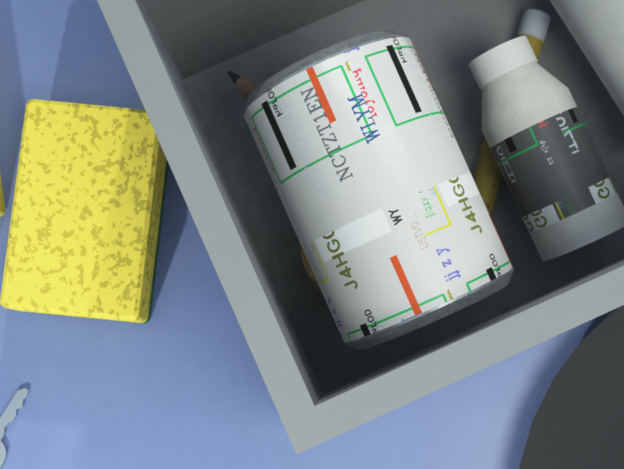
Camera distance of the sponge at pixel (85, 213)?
It's 505 millimetres away.
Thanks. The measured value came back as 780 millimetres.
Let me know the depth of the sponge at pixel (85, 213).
Depth: 780 millimetres.
